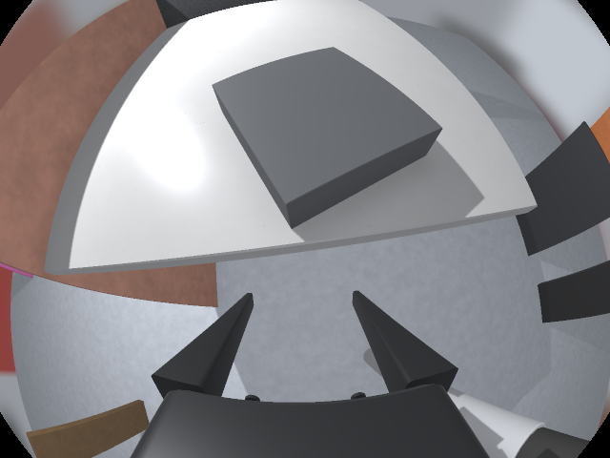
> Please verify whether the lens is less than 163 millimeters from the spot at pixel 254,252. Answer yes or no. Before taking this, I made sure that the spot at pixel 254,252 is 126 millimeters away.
Yes.
